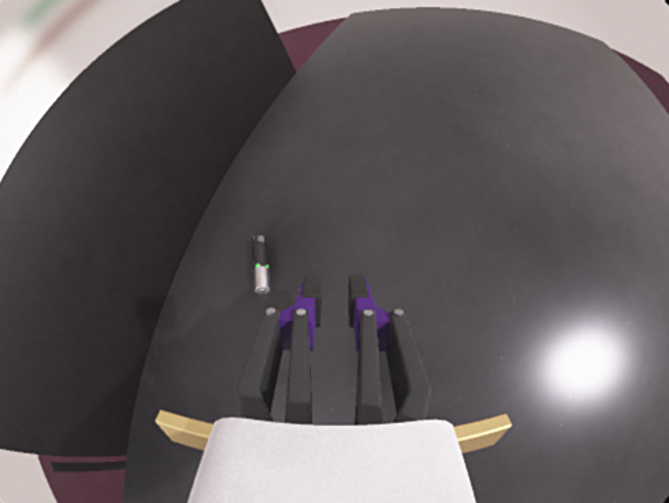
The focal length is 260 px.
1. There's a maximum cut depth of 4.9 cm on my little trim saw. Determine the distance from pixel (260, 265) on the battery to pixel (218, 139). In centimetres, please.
approx. 68.5 cm
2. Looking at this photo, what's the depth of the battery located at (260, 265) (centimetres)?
approx. 27.2 cm
